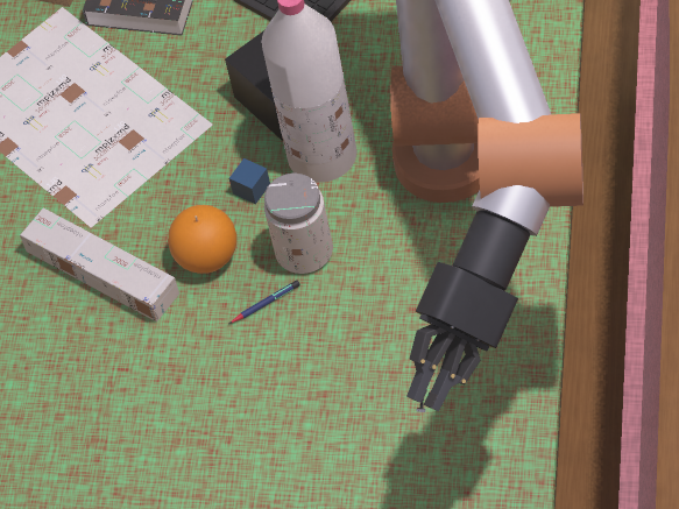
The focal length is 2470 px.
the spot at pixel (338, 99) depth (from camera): 2.97 metres
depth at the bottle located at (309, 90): 2.92 metres
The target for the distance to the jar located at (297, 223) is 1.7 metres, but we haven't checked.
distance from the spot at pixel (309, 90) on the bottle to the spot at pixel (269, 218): 0.16 metres
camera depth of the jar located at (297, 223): 2.91 metres
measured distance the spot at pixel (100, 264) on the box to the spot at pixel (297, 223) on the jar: 0.26 metres
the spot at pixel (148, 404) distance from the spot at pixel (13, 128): 0.46 metres
